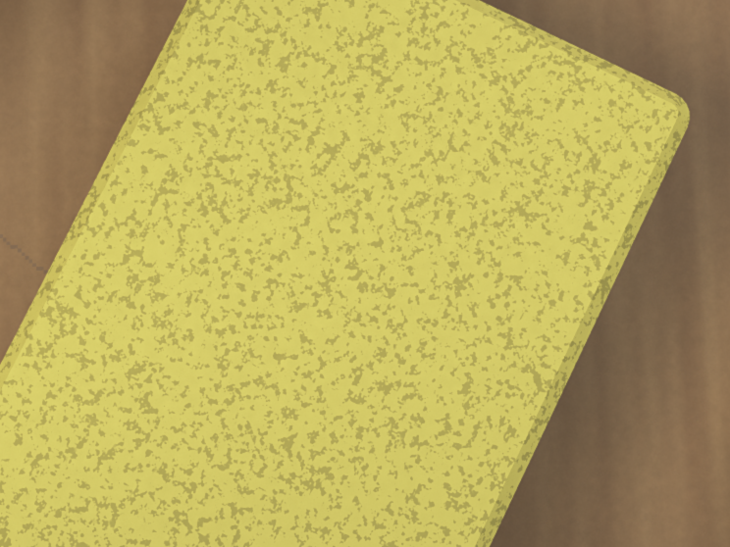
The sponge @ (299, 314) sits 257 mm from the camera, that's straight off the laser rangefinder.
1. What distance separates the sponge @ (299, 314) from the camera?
257 mm
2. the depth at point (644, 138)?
261 mm
